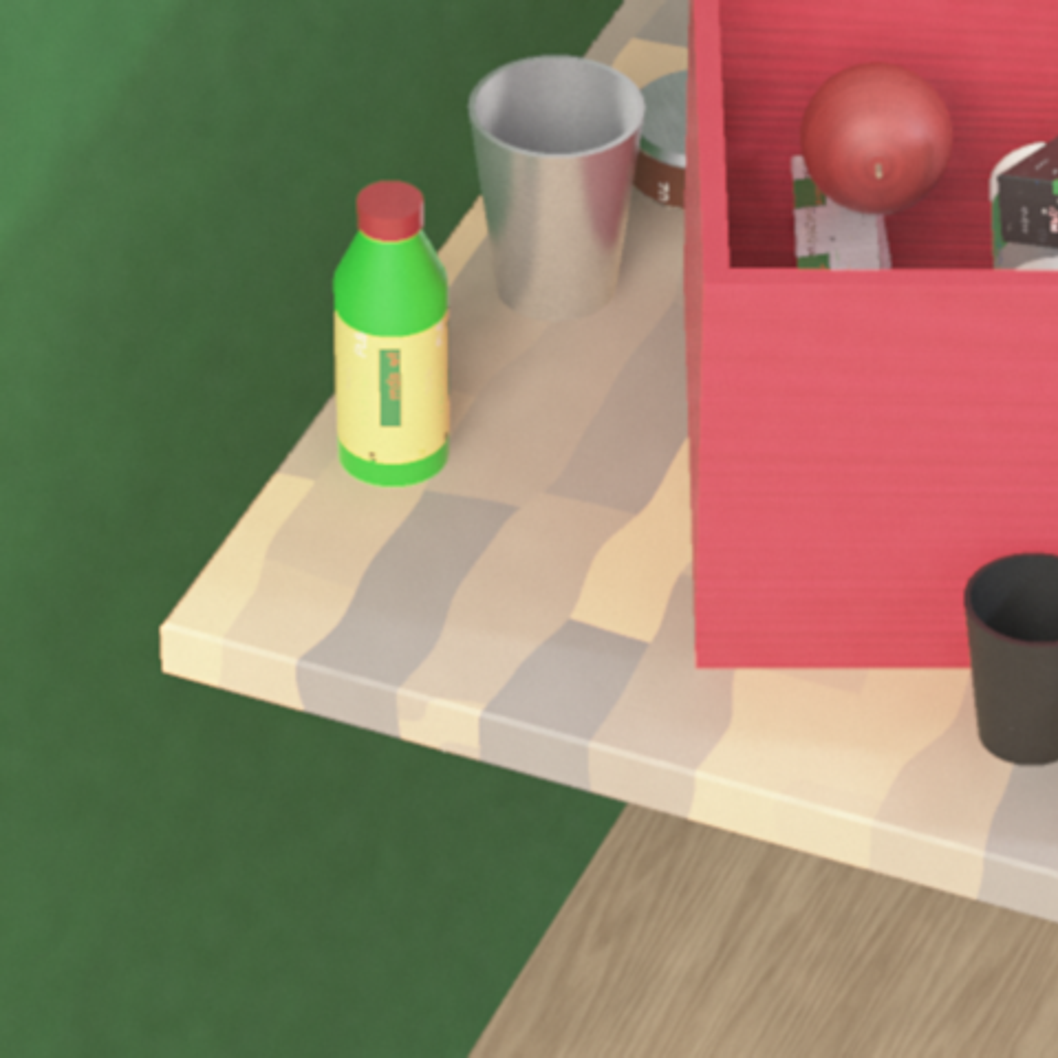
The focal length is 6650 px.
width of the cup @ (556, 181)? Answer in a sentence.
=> The physical width of the cup @ (556, 181) comes out to 7 centimetres.
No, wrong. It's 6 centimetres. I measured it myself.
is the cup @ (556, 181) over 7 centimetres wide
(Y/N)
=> N
